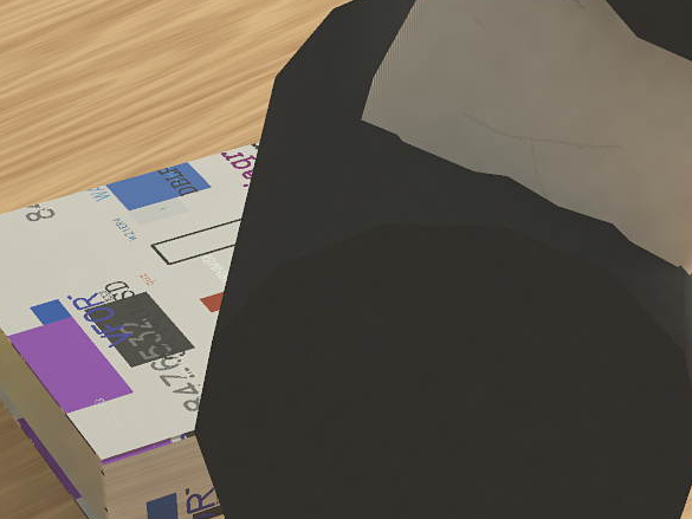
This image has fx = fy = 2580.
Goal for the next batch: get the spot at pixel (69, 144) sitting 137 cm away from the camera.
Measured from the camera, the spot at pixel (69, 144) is 82.6 cm away.
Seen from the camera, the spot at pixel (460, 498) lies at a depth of 40.7 cm.
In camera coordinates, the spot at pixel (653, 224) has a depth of 39.6 cm.
